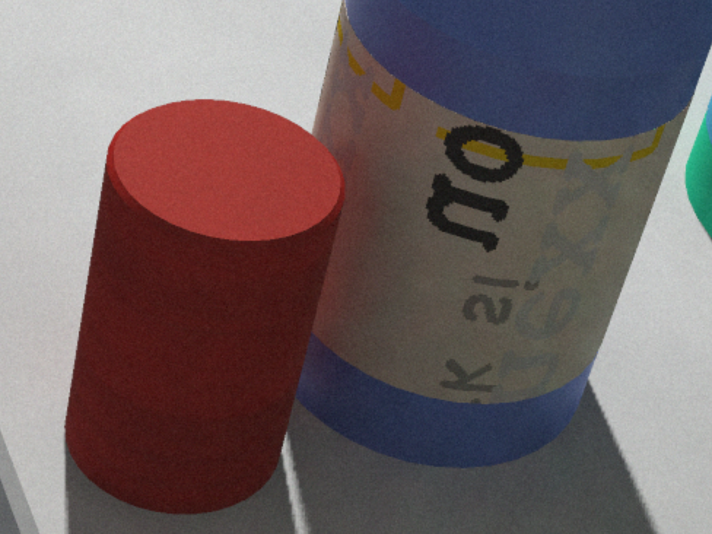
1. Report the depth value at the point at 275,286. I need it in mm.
277 mm
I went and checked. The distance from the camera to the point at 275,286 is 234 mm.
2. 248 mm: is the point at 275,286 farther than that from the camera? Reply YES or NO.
NO
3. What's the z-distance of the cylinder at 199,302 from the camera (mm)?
233 mm
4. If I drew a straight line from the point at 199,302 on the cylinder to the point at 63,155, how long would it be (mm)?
84 mm
